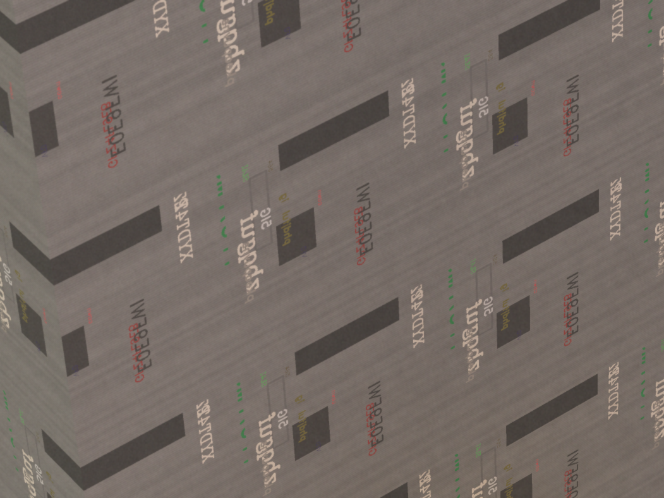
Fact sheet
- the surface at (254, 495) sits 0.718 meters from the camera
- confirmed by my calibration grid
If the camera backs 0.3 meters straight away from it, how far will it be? Going by the figure you gave, it's 1.018 meters.
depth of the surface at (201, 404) The depth is 0.69 meters.
